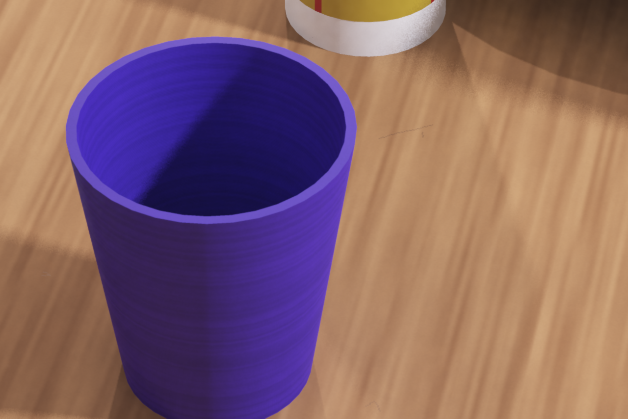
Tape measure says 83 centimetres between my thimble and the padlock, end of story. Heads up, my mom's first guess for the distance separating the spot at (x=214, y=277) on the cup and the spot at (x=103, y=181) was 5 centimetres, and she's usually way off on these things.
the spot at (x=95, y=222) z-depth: 75 centimetres
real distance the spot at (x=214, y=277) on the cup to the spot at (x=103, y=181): 6 centimetres
